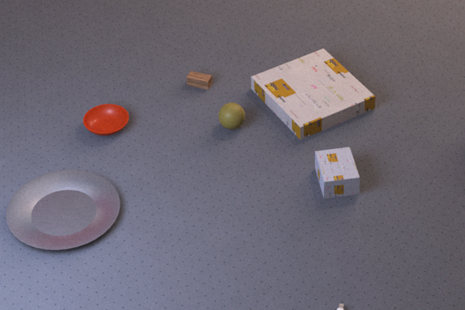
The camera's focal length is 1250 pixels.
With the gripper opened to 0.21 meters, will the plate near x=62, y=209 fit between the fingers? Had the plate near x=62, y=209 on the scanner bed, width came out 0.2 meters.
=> Yes.
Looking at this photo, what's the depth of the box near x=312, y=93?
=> Around 2.41 meters.
